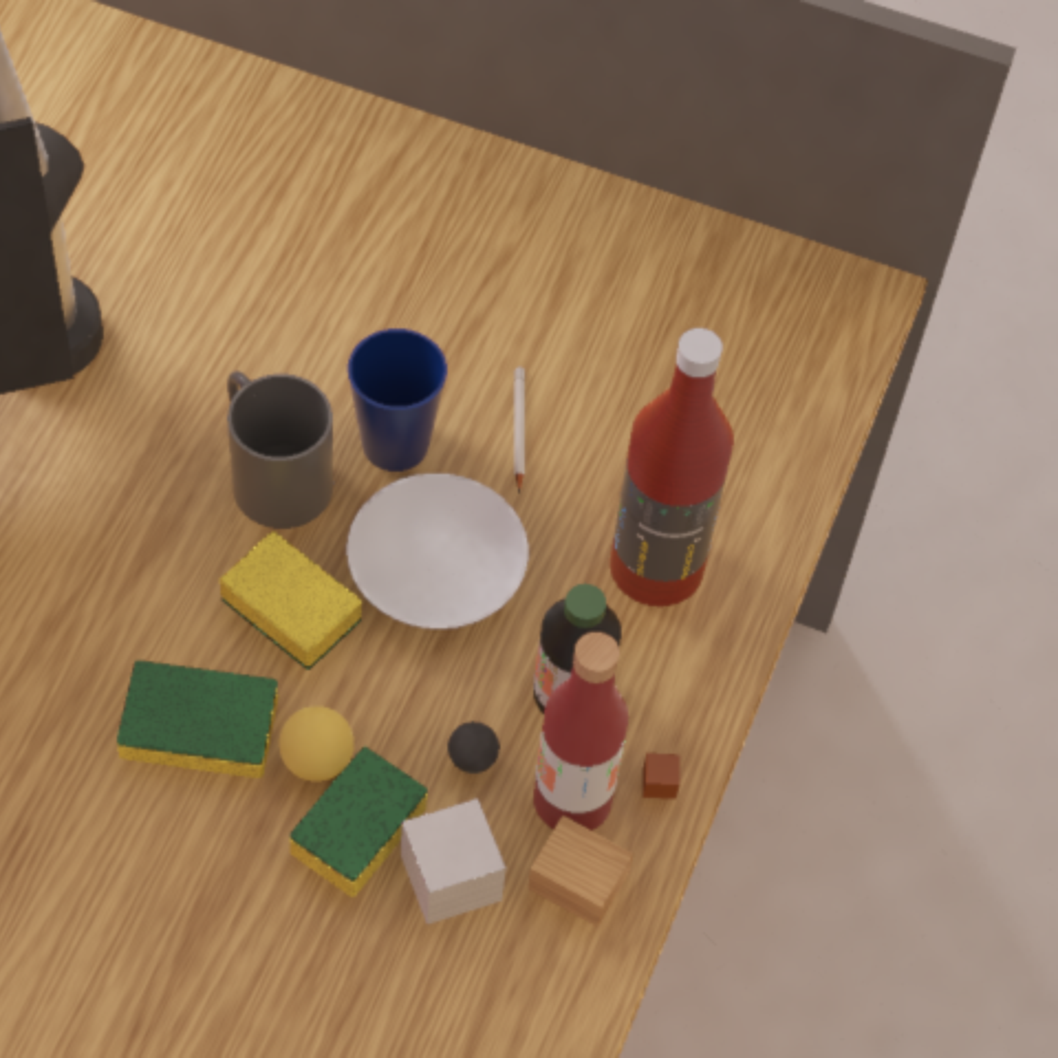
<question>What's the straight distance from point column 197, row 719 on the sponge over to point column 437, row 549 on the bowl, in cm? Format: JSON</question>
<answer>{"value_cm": 25}</answer>
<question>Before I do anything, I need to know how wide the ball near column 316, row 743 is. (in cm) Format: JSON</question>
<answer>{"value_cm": 5}</answer>
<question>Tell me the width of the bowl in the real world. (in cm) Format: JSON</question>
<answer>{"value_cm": 14}</answer>
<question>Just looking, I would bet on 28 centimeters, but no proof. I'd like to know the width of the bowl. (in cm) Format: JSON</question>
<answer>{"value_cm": 14}</answer>
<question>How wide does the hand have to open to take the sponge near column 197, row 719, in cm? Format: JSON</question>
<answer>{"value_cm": 8}</answer>
